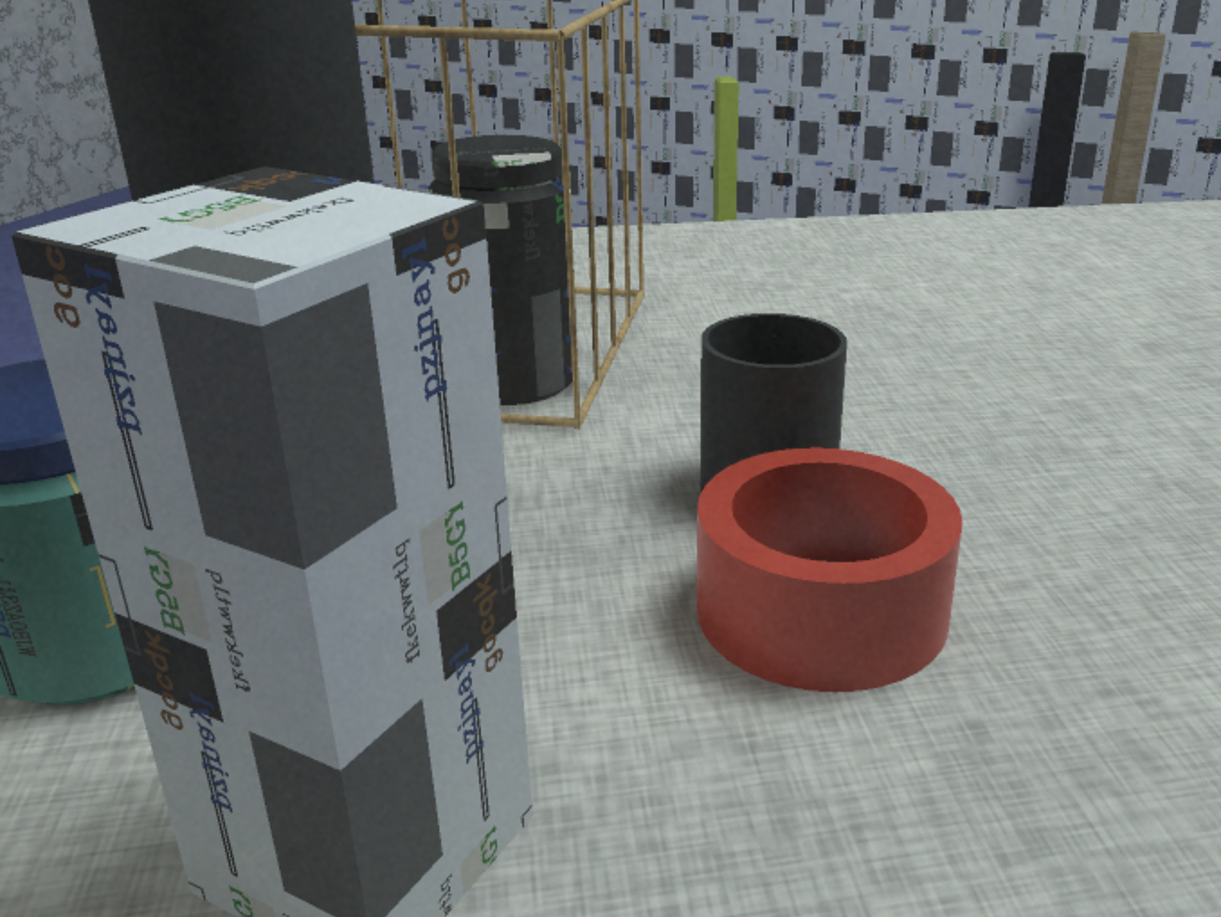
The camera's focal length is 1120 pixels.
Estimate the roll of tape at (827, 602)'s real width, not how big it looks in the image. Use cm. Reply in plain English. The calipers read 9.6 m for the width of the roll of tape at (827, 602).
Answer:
Roughly 9.6 centimetres. The 9.6 m figure must have the wrong number or unit.
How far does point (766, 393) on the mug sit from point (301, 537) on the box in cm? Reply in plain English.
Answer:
27.8 centimetres or so.
